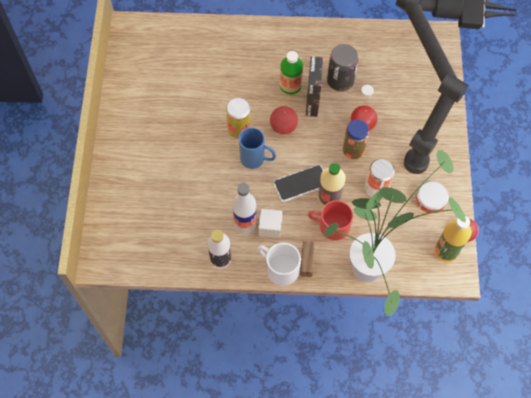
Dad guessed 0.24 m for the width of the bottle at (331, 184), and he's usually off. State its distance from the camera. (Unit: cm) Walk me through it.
Actual size ≈ 6.1 cm
Edge pixels: (320, 182), (343, 187)
Apparent size = √((343 − 320)² + (187 − 182)²) = 24 px
Focal length ≈ 820 px
Depth = focal length × actual size ÷ apparent size = 820 × 6.1 ÷ 24 = 208.4 cm
